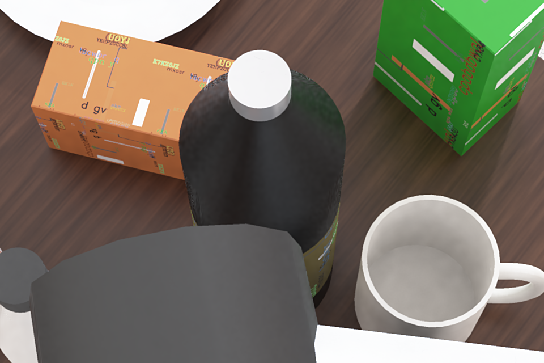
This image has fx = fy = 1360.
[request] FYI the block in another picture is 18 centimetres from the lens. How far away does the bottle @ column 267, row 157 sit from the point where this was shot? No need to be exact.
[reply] 67 centimetres.
